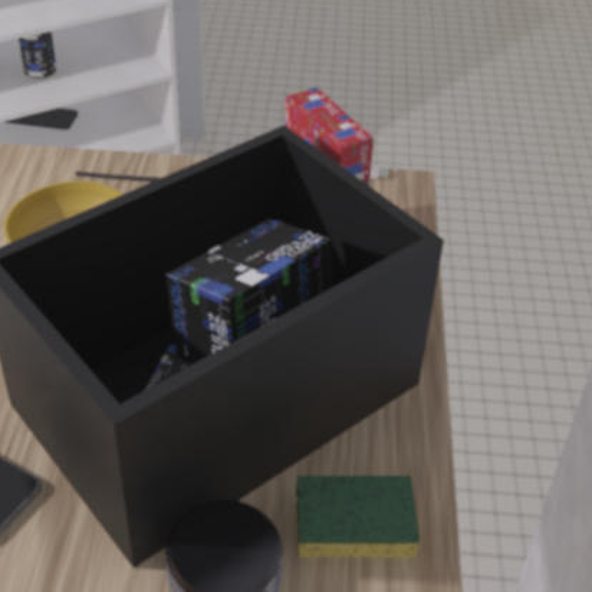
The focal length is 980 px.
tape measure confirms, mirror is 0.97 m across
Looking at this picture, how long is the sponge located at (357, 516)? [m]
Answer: 0.091 m.
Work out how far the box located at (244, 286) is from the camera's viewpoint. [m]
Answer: 0.735 m.
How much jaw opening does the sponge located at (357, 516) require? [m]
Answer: 0.061 m.
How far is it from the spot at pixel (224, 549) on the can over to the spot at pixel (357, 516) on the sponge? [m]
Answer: 0.105 m.
